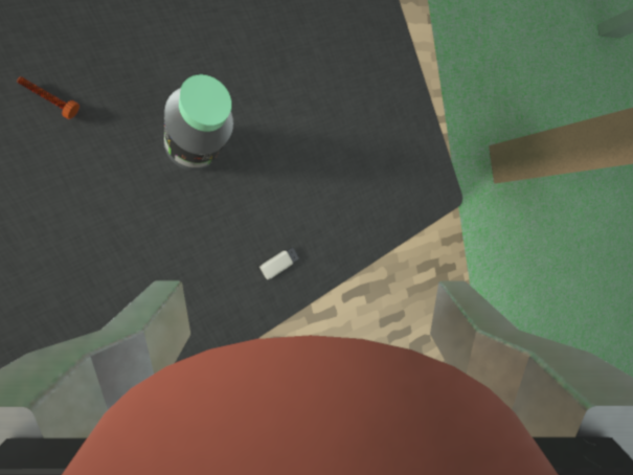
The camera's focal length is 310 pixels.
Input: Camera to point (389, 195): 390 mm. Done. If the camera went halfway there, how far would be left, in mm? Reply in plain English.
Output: It works out to 195 mm.
